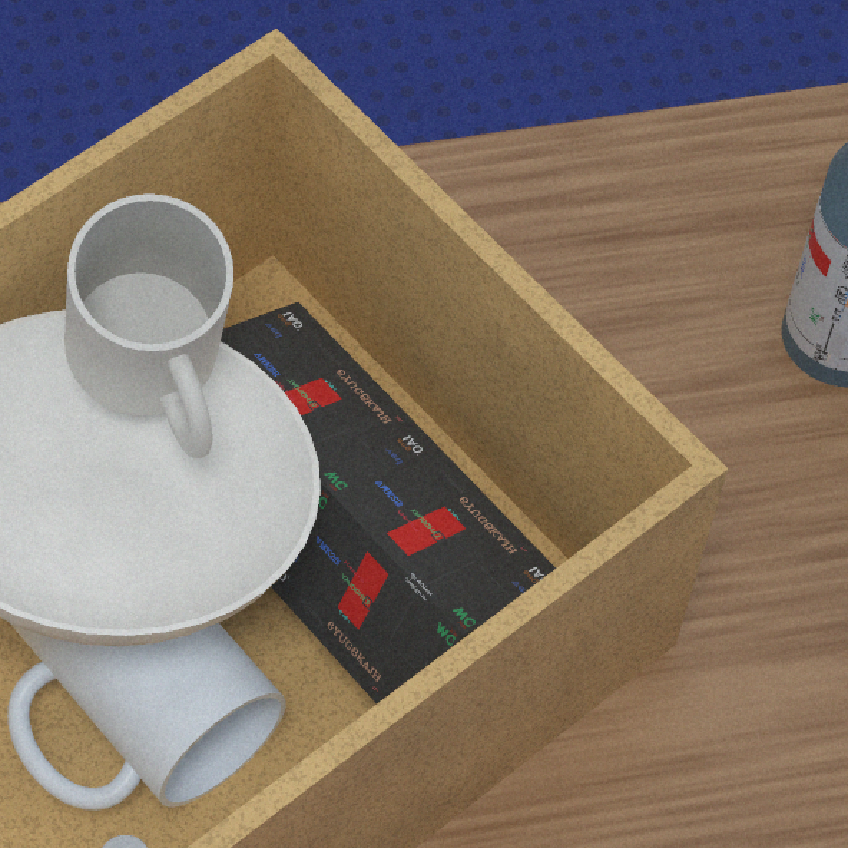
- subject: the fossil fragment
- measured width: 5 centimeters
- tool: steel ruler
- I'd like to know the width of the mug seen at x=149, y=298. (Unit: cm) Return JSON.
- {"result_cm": 7}
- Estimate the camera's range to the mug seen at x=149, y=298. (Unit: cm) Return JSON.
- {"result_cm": 123}
